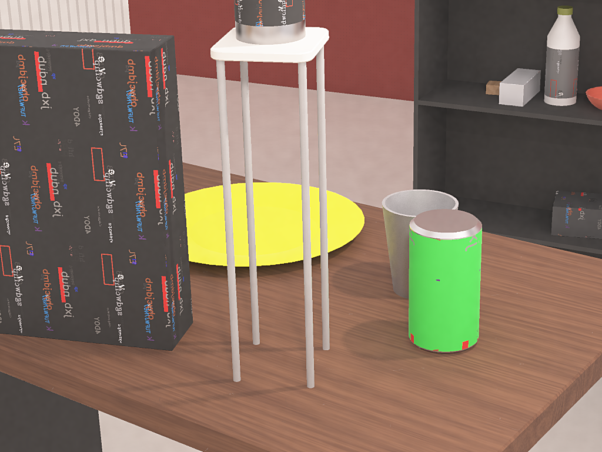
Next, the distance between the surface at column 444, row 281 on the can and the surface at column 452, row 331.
Approx. 0.052 m
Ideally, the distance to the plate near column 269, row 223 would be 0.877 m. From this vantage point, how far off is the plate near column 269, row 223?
Approx. 1.448 m
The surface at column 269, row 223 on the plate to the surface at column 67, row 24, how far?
Approx. 1.072 m
